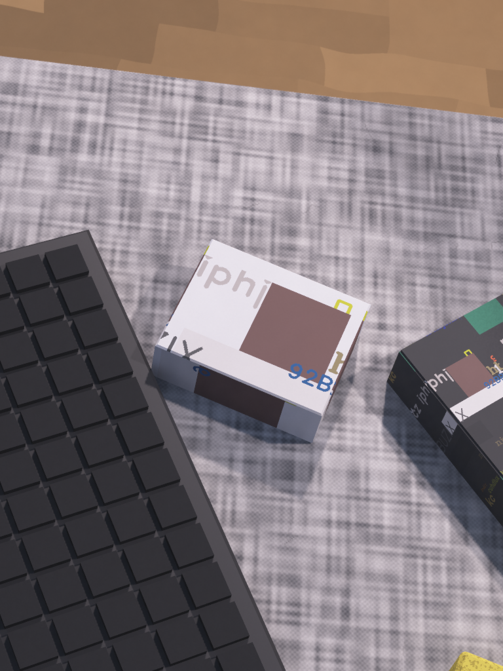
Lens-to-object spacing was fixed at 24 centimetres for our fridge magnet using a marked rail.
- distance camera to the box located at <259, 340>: 70.8 centimetres
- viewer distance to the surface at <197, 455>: 70.3 centimetres
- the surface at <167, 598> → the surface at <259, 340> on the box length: 12.9 centimetres
